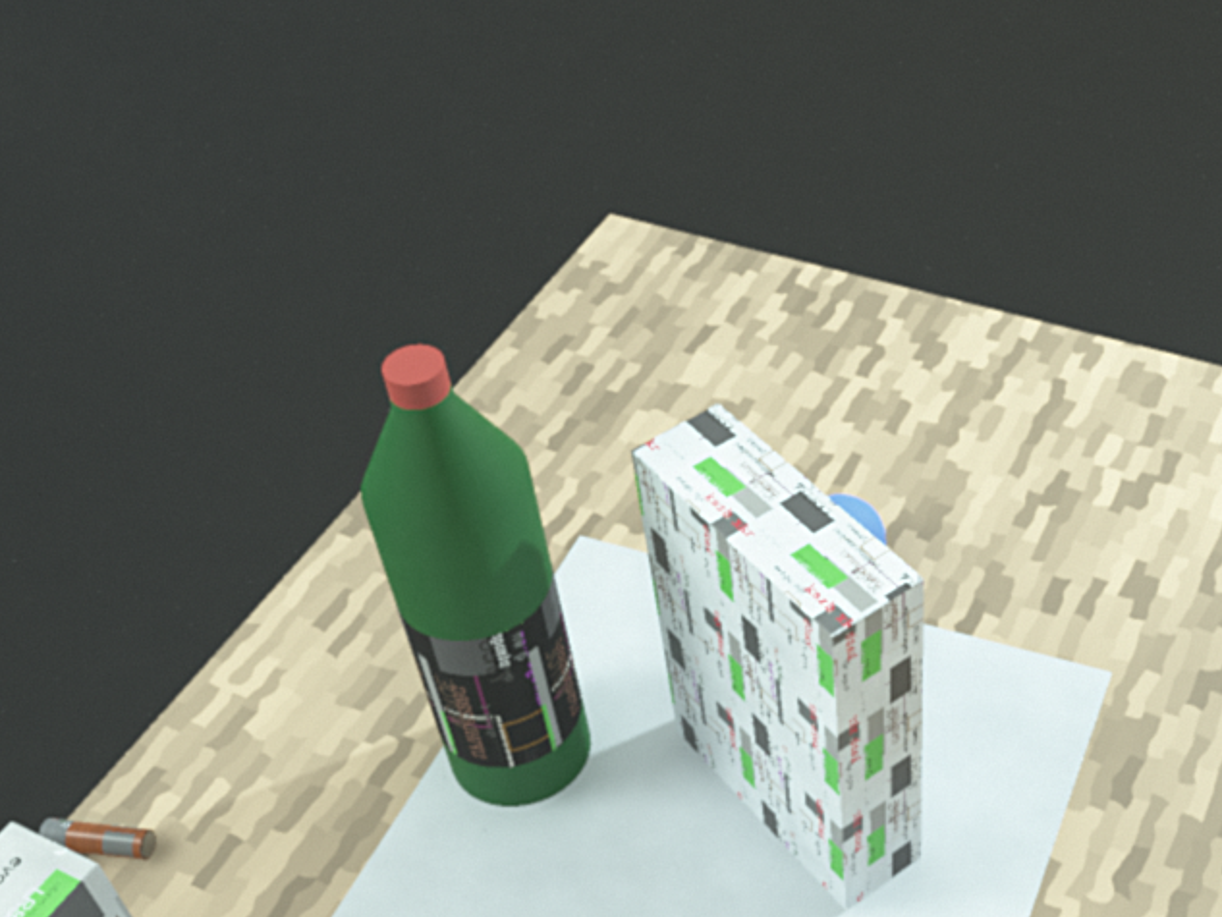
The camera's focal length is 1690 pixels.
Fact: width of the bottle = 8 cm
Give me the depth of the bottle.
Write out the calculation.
Physical span = 8.0 cm (your figure)
Opposite edges: (396, 600), (546, 550)
Span in pixels = √((546 - 396)² + (600 - 550)²) = 158 px
Depth = focal length · physical span / span in pixels = 1690 · 8.0 / 158 = 85.6 cm
